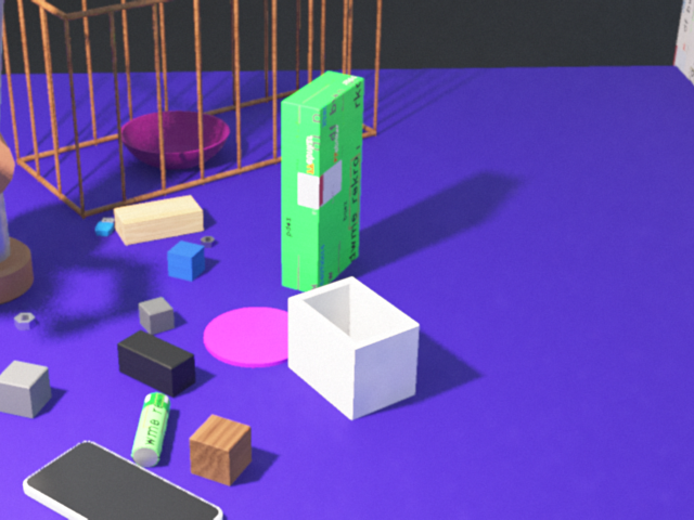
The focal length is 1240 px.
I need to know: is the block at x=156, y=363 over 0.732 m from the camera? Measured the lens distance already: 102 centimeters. Yes.
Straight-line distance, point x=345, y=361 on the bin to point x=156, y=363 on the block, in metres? 0.159 m.
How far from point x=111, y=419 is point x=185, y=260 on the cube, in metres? 0.231 m.
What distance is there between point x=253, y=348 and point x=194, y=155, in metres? 0.363 m.
